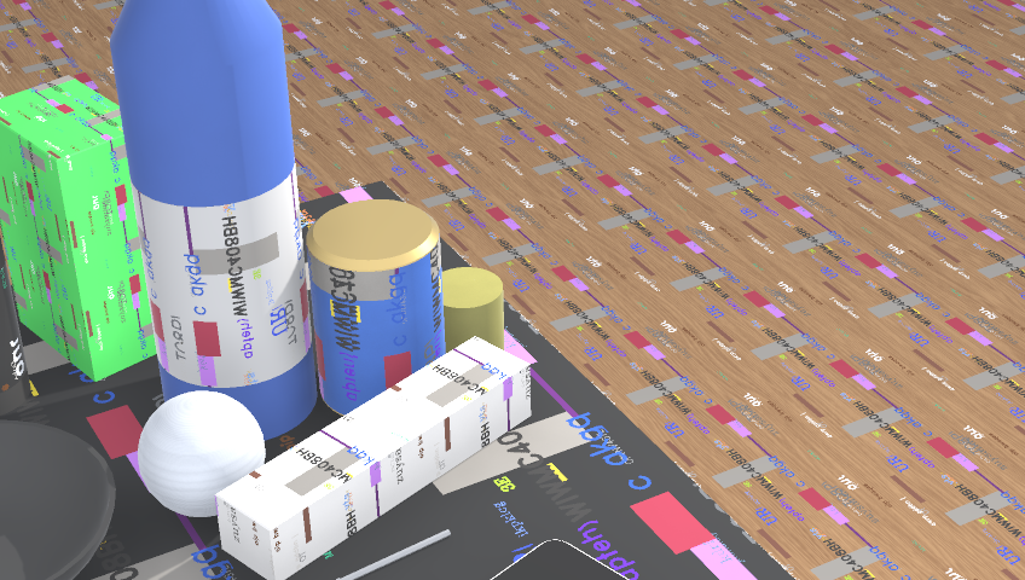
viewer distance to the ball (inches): 37
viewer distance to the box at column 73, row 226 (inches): 40
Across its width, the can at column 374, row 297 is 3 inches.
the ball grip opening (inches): 3
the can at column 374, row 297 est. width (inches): 3
